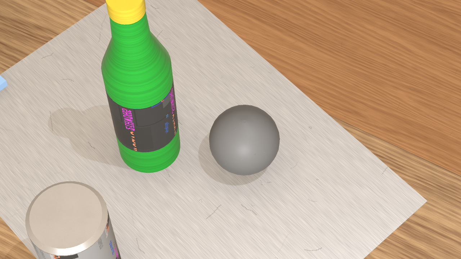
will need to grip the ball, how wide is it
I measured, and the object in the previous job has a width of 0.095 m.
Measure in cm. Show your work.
Distance from the camera ≈ 87.4 cm
Opposite edges: (212, 125), (276, 154)
Apparent size = √((276 - 212)² + (154 - 125)²) = 70 px
Focal length ≈ 940 px
Real size = distance from the camera · apparent size / focal length = 87.4 · 70 / 940 = 6.5 cm
